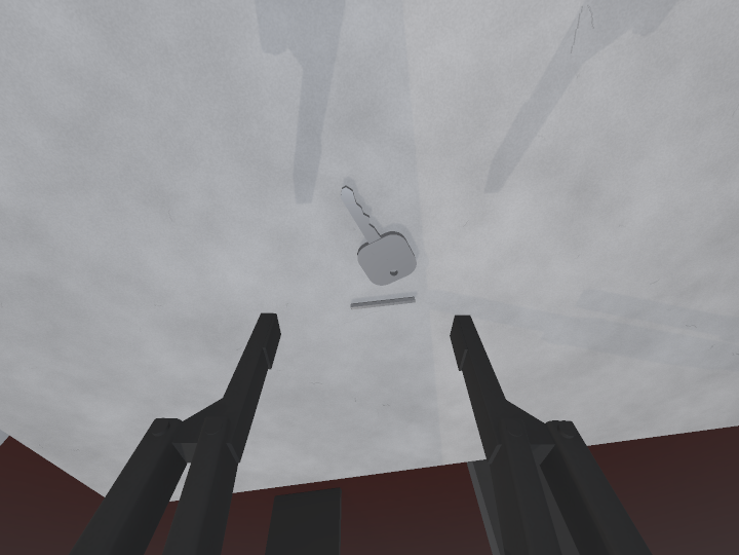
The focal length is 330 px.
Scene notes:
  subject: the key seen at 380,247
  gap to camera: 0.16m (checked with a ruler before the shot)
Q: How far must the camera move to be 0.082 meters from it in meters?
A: 0.078
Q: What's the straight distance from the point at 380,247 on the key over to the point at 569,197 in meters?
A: 0.092
